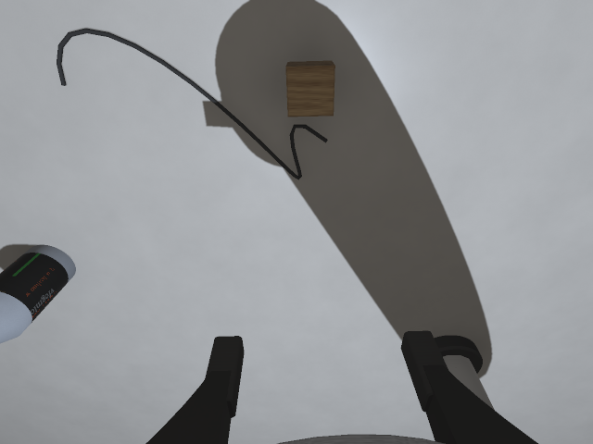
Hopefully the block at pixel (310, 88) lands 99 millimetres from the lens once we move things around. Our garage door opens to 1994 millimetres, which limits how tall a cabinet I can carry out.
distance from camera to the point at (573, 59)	264 millimetres
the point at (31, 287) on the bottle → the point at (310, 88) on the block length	337 millimetres
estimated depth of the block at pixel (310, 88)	246 millimetres
